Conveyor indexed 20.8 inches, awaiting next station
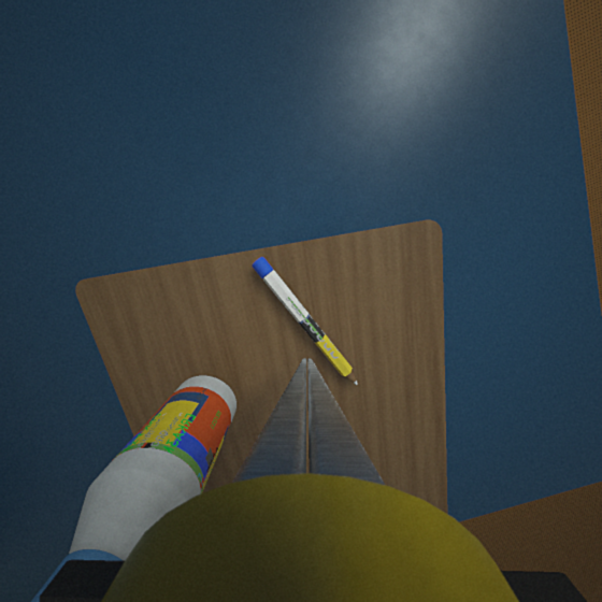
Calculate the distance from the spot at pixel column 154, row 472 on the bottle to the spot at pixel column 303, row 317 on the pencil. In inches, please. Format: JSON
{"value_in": 4.6}

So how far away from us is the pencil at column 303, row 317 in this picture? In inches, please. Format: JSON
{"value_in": 6.4}

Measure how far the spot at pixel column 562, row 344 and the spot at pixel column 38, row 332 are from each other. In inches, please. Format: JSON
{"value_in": 17.2}

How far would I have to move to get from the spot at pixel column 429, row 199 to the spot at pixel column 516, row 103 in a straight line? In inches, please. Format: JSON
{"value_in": 3}

